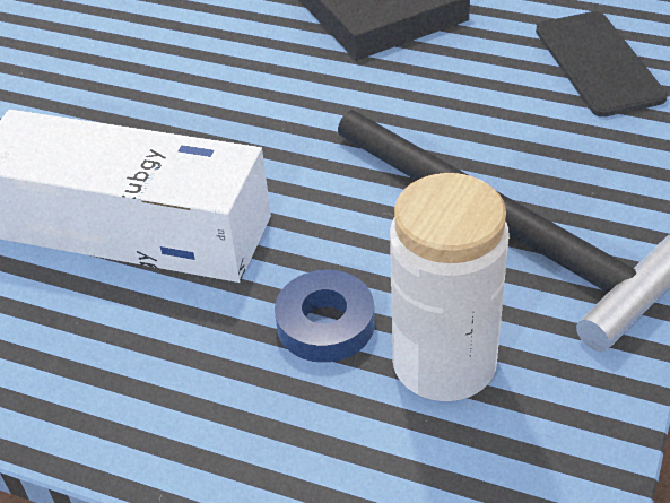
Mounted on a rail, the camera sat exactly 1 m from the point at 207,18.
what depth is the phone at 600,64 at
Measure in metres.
~0.907 m.
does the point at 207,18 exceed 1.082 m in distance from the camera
No.
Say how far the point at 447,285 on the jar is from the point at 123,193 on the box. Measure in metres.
~0.255 m.
